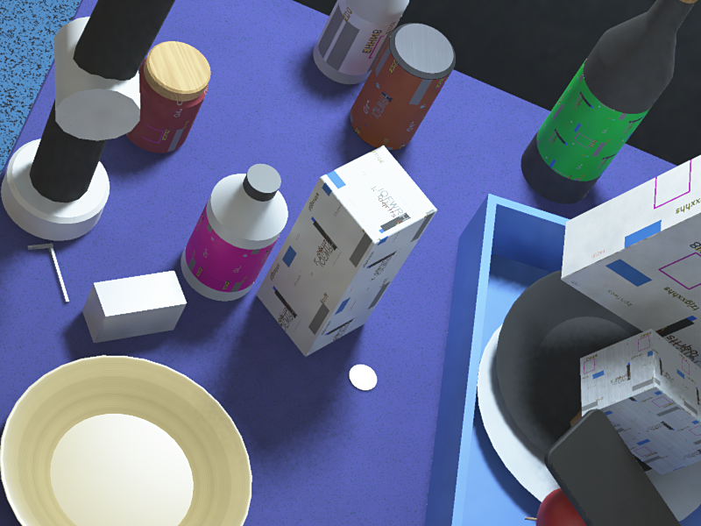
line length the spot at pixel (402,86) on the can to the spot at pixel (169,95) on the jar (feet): 0.7
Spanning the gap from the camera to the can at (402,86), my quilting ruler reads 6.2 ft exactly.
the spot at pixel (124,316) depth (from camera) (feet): 5.6
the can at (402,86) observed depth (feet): 6.2
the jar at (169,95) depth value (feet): 5.9
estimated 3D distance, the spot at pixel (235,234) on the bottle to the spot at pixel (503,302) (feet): 1
